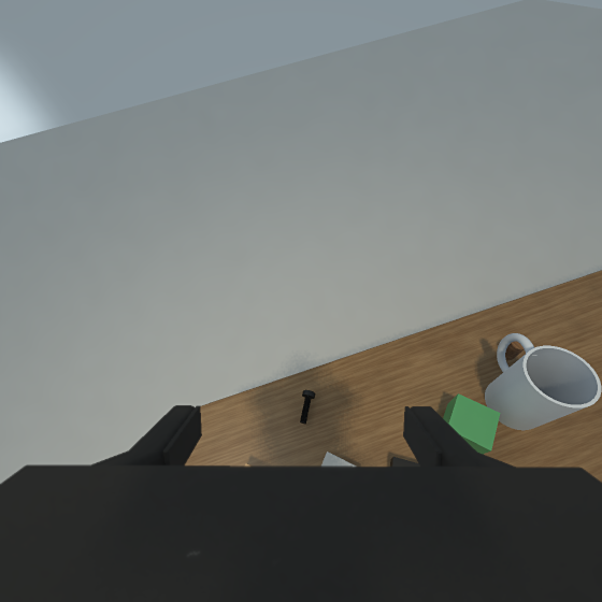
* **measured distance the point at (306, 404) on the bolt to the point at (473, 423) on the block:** 21 centimeters
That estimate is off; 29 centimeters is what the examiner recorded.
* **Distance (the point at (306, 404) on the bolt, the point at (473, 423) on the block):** 29 centimeters
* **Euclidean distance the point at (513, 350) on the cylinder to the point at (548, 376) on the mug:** 7.5 centimeters
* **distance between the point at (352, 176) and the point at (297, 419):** 266.6 centimeters
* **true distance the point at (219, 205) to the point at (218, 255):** 70.3 centimeters
